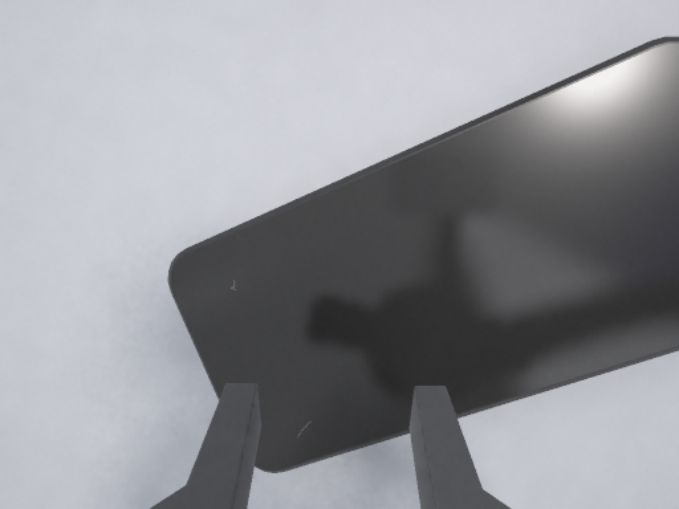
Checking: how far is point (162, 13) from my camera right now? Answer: 5.6in
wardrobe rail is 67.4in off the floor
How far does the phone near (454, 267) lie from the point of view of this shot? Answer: 5in
